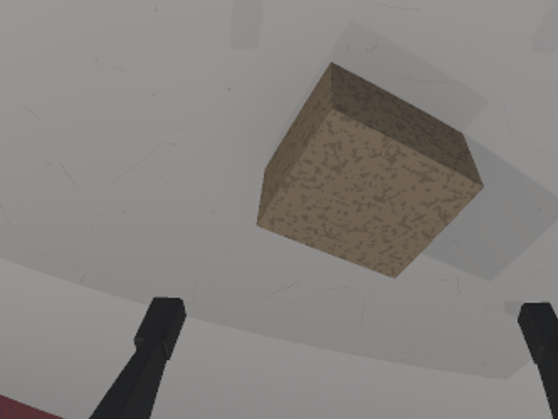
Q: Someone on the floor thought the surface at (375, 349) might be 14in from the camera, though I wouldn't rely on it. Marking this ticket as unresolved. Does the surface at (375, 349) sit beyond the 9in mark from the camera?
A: Yep.
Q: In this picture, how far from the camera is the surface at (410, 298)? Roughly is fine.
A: Roughly 10in.
